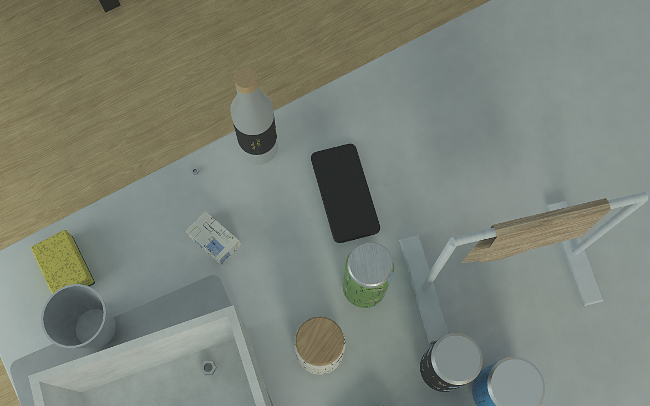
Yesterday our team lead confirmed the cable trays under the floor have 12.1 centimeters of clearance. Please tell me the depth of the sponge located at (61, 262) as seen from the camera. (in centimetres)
About 108.5 cm.
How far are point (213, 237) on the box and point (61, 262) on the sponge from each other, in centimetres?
About 22.2 cm.
